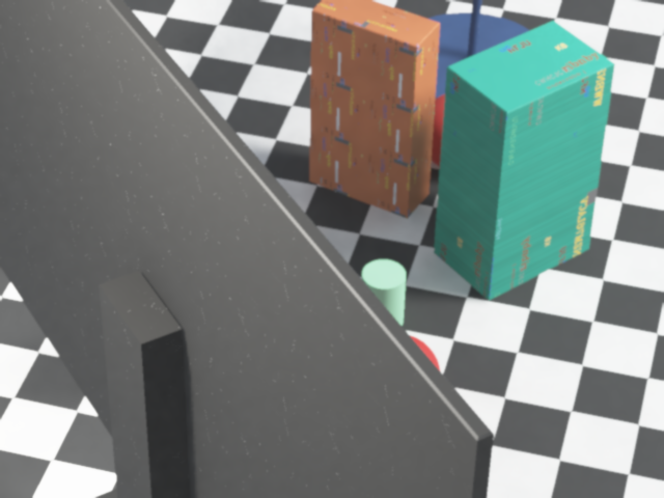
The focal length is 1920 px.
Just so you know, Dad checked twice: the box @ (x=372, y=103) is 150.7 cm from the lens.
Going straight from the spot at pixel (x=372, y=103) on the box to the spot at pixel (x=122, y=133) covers 48.8 cm.
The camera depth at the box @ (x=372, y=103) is 150.7 cm.
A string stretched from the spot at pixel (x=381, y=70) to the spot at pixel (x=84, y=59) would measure 45.6 cm.
